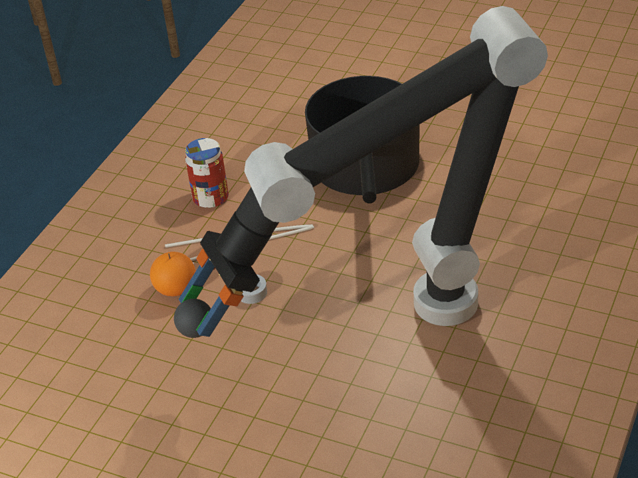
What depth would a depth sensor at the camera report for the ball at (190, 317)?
Roughly 1.79 m from the viewpoint.
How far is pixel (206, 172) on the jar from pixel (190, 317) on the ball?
Looks like 0.4 m.
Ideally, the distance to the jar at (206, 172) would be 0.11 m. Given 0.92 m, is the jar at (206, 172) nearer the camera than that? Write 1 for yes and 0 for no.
0
